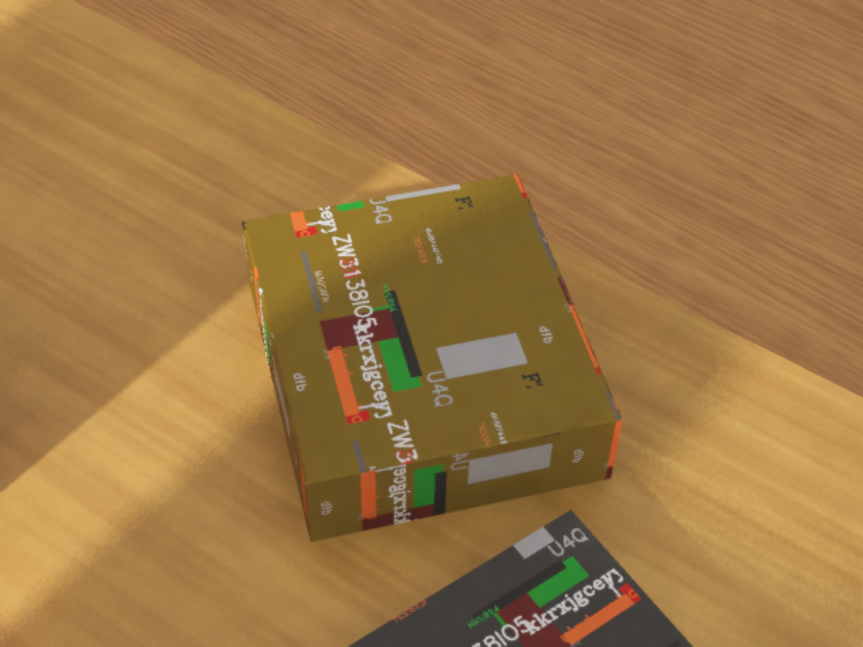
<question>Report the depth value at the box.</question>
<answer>362mm</answer>
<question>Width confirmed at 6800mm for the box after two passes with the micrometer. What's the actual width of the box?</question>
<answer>That 6800mm doesn't fit this picture. I'd estimate 80mm.</answer>
